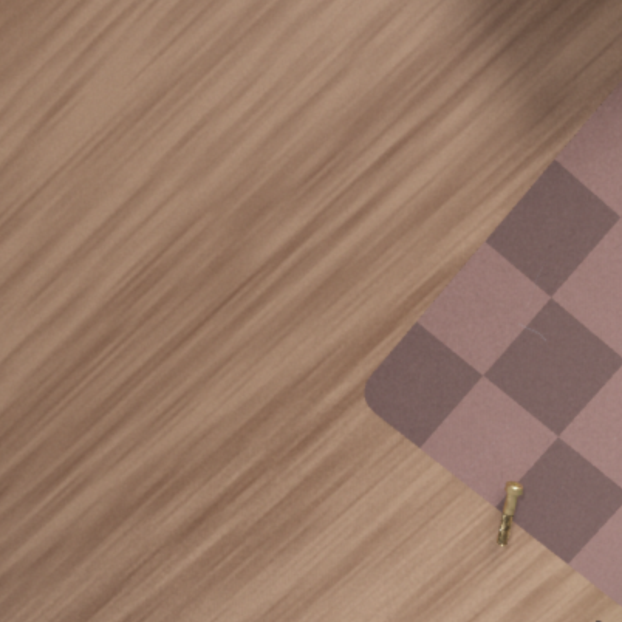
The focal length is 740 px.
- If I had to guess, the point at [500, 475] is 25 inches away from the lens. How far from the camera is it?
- 10 inches.
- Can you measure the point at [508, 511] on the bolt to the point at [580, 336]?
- 3 inches.
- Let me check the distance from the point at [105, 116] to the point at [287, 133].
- 2 inches.
